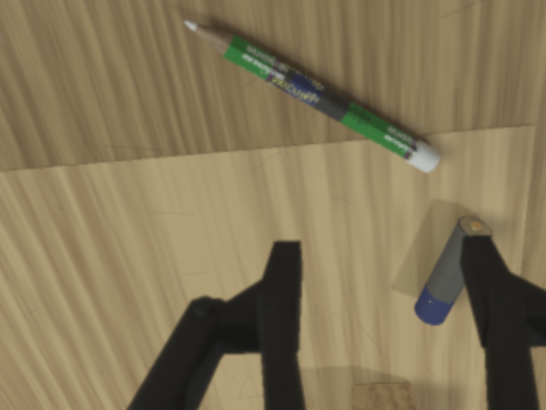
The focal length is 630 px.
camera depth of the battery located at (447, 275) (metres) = 0.248
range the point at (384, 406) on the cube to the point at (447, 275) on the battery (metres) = 0.087
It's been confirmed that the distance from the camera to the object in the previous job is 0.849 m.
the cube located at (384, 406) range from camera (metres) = 0.302
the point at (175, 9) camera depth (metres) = 0.203
